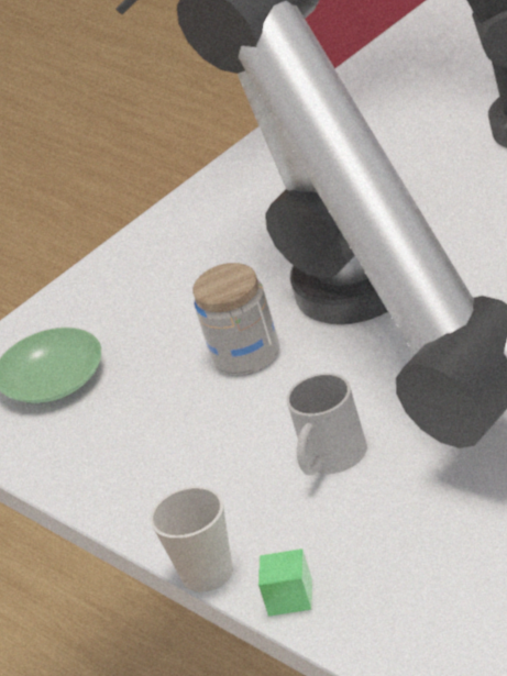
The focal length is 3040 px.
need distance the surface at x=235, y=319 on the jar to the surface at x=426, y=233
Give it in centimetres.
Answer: 29 centimeters
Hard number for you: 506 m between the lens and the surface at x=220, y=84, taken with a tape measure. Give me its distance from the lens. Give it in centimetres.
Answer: 506 m can't be right. It looks like about 506 centimeters.
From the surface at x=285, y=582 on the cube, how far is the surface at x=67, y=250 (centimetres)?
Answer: 191 centimeters
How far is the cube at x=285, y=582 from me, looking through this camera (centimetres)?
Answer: 294 centimeters
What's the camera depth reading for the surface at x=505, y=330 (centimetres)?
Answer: 298 centimeters
